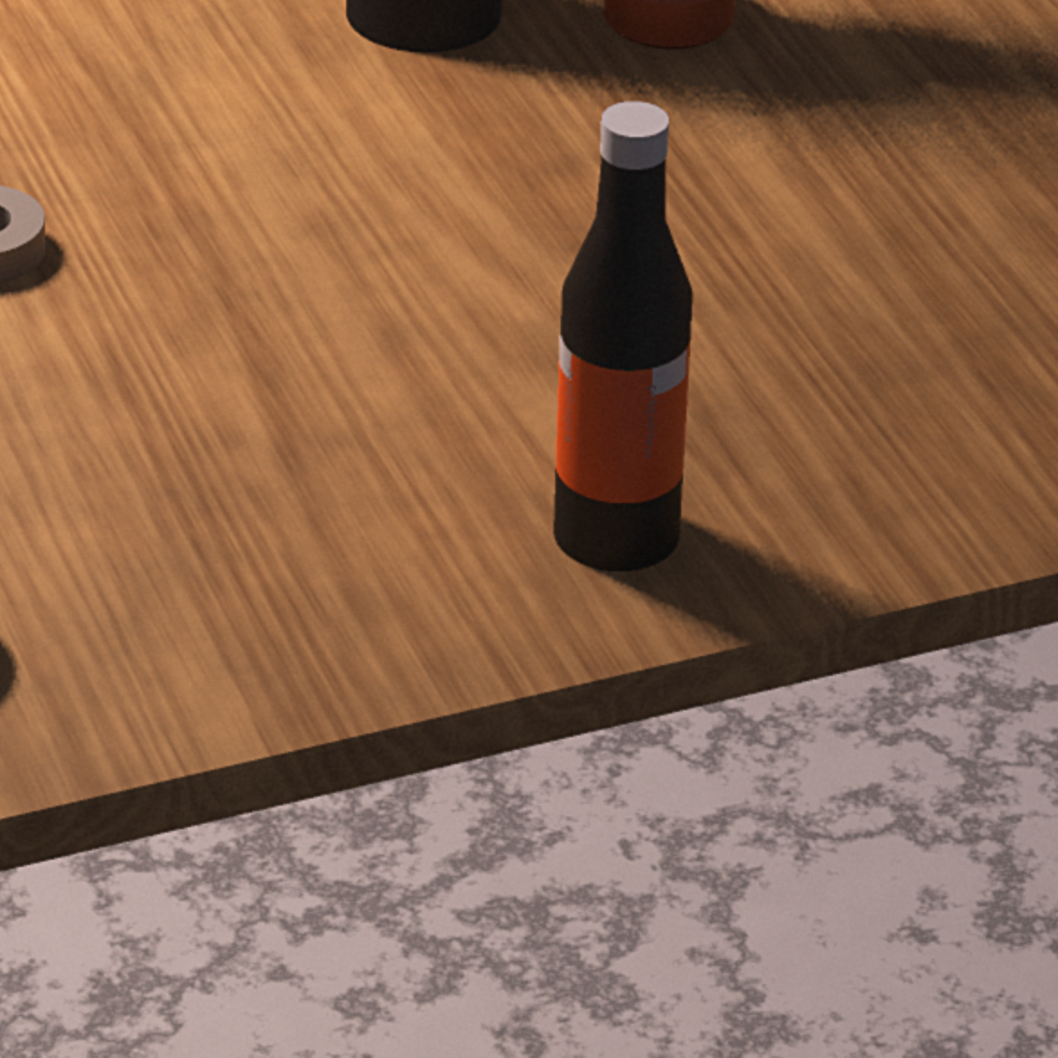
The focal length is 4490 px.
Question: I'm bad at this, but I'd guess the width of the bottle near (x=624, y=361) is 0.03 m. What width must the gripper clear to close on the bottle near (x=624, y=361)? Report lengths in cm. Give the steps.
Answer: Depth ≈ 204.6 cm
Edge pixels: (561, 333), (689, 339)
Size in pixels = sqrt((689 - 561)^2 + (339 - 333)^2) = 128 px
True size = depth * size in pixels / focal length = 204.6 * 128 / 4490 = 5.8 cm
